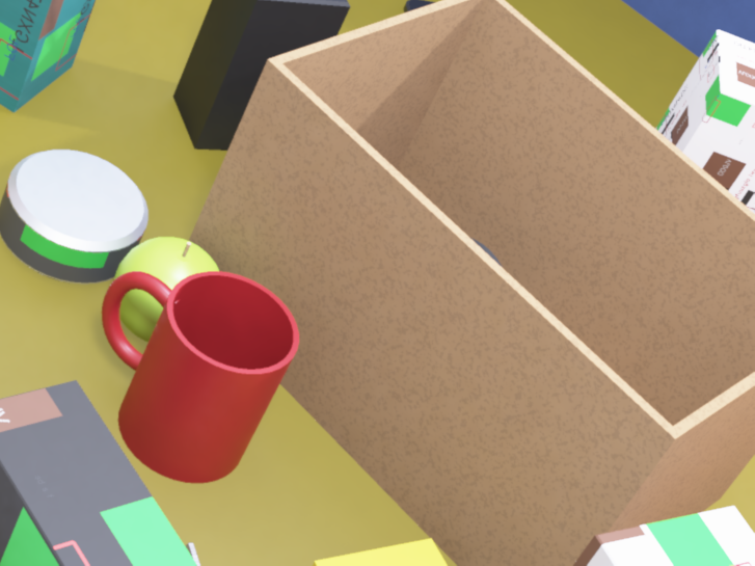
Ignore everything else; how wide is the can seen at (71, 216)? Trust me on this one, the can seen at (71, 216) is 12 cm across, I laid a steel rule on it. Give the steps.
Real size = 12.0 cm, as given
No estimate is needed, so the answer is 12.0 cm.
